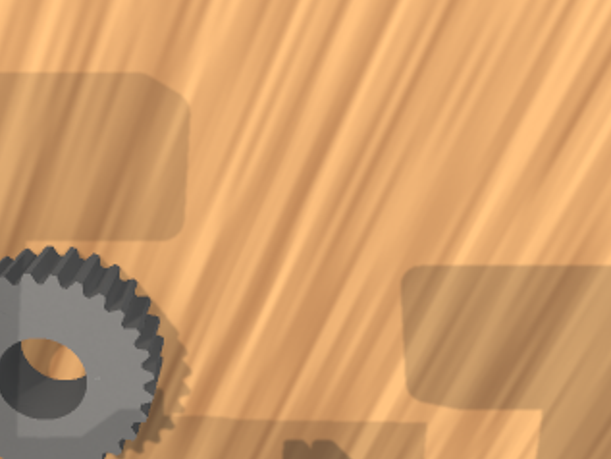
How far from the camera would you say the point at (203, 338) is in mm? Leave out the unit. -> 161
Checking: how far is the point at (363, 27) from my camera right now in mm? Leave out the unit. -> 146
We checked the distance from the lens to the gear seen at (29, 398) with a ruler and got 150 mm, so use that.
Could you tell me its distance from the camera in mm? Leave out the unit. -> 150
